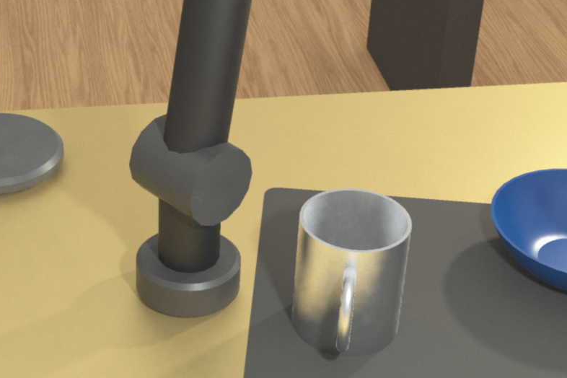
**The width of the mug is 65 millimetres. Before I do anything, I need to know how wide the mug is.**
65 millimetres.

